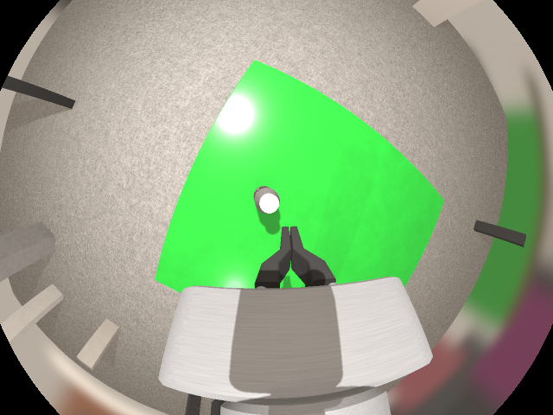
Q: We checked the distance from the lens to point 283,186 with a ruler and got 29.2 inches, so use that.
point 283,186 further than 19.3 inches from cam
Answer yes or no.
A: yes
